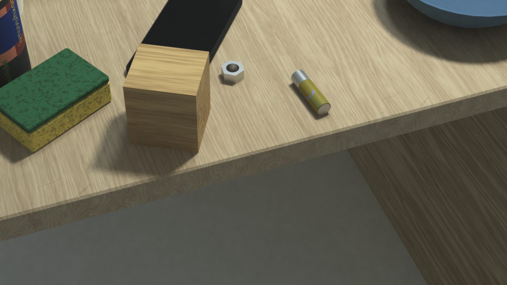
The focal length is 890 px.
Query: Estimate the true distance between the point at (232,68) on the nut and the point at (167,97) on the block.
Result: roughly 12.7cm
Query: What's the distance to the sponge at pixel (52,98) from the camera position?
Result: roughly 76.6cm
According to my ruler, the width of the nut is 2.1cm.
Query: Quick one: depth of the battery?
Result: roughly 80.6cm
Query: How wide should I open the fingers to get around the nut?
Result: 2.1cm
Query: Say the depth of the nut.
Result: roughly 84.1cm
